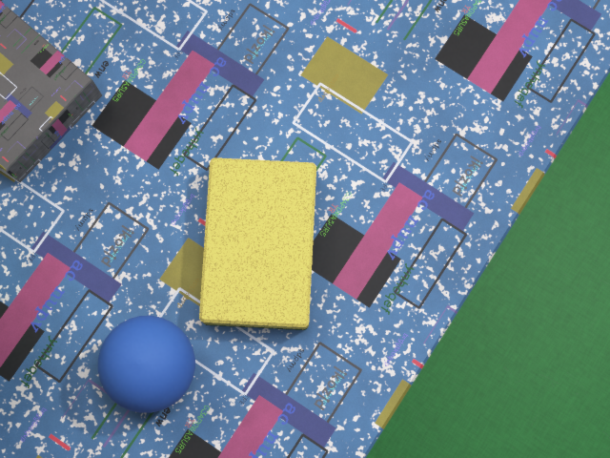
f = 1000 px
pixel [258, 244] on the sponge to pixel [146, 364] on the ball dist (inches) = 4.4
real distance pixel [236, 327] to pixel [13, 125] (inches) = 8.1
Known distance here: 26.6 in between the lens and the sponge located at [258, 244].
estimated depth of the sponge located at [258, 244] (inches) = 26.6
